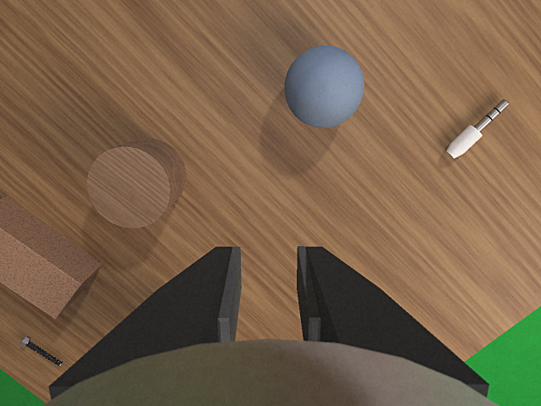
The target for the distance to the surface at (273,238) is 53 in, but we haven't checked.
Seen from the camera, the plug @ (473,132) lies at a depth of 12 in.
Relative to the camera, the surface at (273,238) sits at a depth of 14 in.
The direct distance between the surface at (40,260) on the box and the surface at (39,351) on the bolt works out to 5 in.
